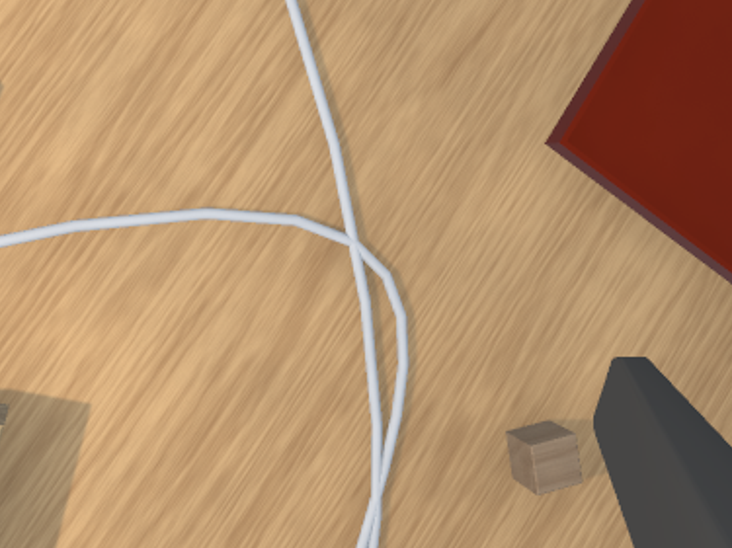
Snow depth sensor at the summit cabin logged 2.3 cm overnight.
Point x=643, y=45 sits 38 cm from the camera.
